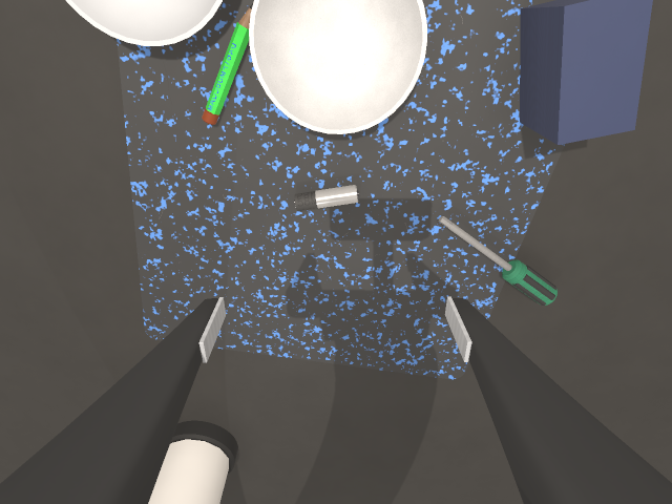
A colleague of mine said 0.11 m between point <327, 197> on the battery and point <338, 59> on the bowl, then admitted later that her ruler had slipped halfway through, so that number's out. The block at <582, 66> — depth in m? Maybe 0.229 m.
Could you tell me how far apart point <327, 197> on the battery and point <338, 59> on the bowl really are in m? I get 0.1 m.
